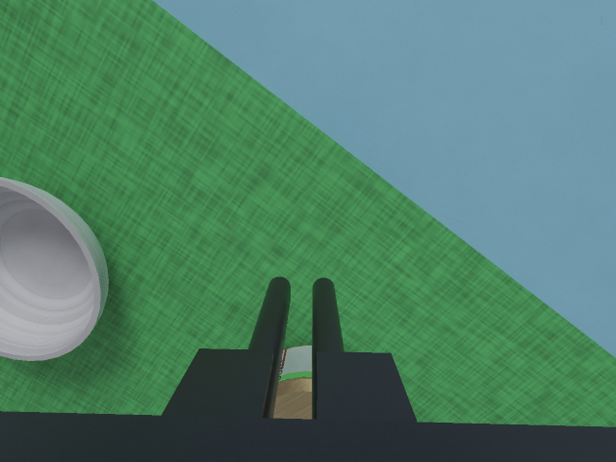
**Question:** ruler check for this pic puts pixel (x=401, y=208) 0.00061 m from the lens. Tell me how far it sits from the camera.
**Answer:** I think there's been a mix-up: it looks like 0.17 m, not 0.00061 m.

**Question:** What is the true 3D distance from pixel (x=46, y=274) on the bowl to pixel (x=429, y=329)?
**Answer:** ~0.215 m

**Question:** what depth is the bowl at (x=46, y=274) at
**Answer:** Its depth is about 0.191 m.

